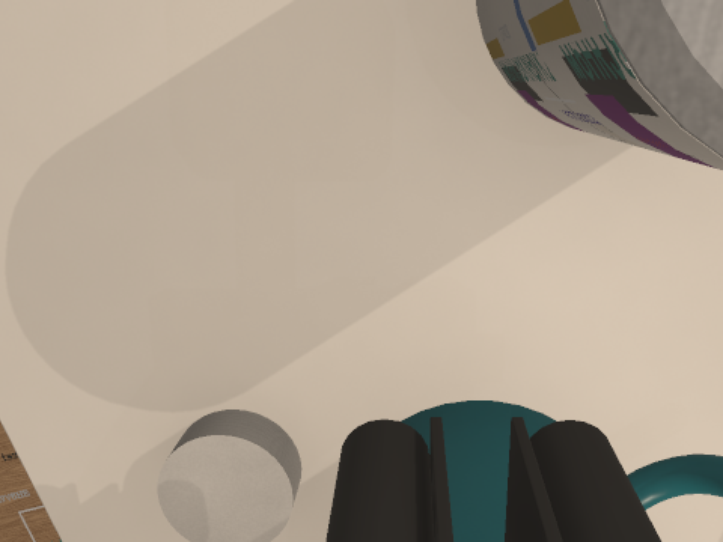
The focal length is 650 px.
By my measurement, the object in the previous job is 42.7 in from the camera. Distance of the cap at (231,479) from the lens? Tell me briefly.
Maybe 7.4 in.
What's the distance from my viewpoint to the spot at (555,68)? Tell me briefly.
I'd say 3.9 in.
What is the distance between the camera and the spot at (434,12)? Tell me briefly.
Maybe 6.5 in.
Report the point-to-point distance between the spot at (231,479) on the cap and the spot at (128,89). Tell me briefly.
I'd say 4.4 in.
